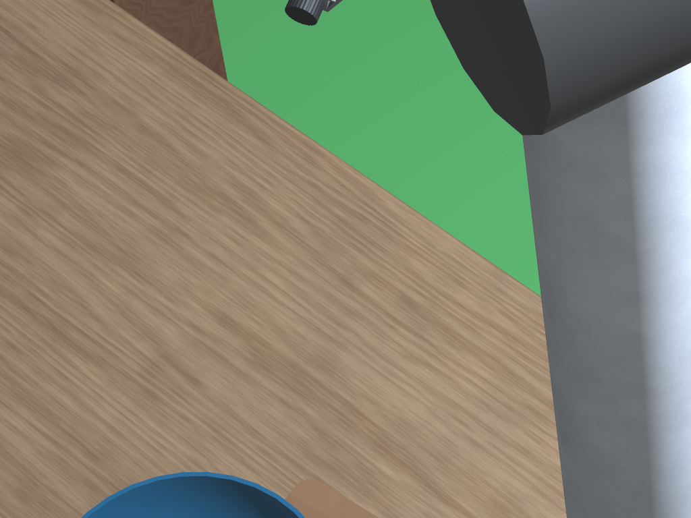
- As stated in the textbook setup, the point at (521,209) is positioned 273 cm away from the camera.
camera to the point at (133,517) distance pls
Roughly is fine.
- ~150 cm
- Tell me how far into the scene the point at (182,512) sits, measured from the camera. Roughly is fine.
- ~151 cm
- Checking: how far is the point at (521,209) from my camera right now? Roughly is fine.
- 273 cm
